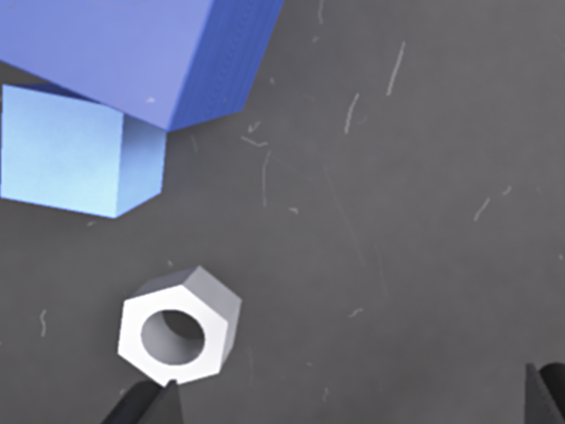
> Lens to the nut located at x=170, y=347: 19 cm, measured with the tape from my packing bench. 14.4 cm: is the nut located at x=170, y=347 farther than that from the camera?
yep
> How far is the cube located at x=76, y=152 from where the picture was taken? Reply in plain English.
The camera is 15.2 cm from the cube located at x=76, y=152.
